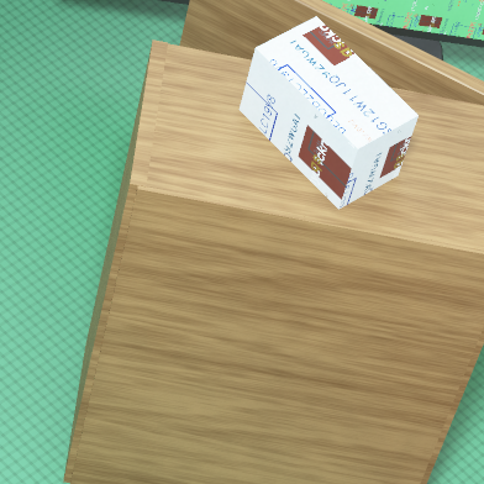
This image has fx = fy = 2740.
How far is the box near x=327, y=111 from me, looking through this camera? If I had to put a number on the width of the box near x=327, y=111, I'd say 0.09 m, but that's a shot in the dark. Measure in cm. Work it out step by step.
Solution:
Physical size ≈ 9.5 cm
Edges: (283, 154), (369, 68)
Size in pixels = √((369 − 283)² + (154 − 68)²) = 122 px
Depth = focal length × physical size ÷ size in pixels = 2740 × 9.5 ÷ 122 = 213.4 cm
